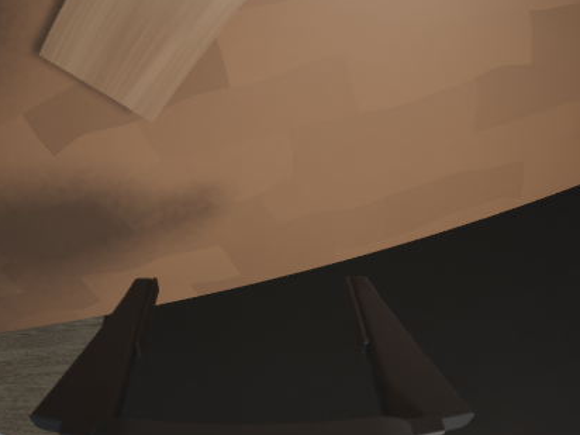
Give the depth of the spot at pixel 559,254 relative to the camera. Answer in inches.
Approximately 21.2 in.
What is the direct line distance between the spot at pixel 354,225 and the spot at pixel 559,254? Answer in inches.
19.4 in
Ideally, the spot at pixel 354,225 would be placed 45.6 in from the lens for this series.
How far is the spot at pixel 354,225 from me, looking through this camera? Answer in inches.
I'd estimate 10.3 in.
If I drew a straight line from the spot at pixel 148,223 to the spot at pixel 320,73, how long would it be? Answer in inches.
I get 5.6 in.
